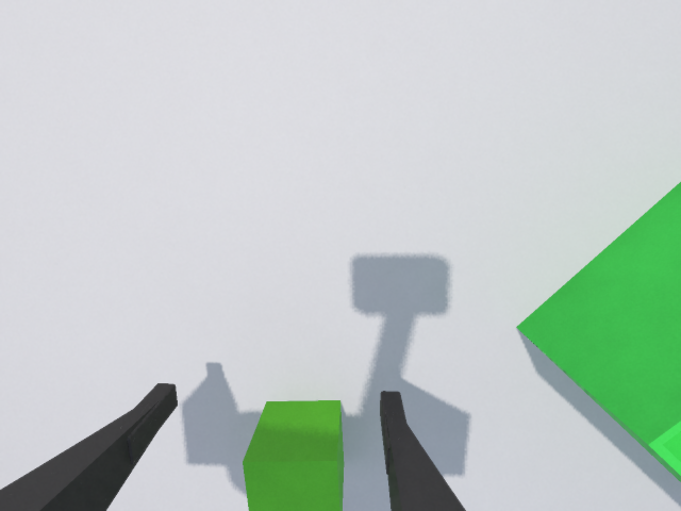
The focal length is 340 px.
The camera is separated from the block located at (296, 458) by 6 inches.
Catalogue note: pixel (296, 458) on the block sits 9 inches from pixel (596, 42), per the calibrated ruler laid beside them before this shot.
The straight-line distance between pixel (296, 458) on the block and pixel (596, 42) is 9 inches.
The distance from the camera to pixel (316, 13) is 6 inches.
